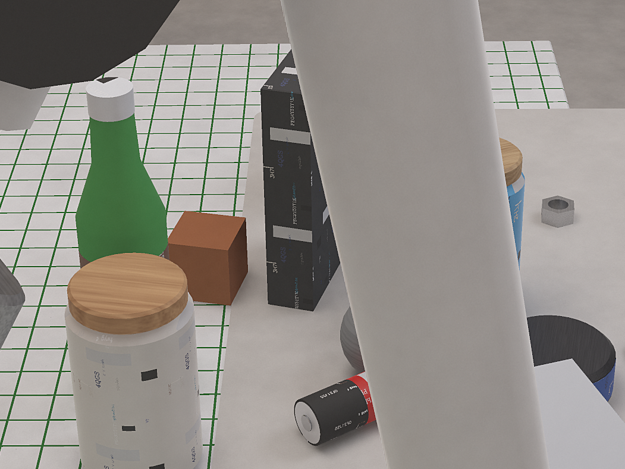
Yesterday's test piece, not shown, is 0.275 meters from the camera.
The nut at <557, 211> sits 1.311 meters from the camera.
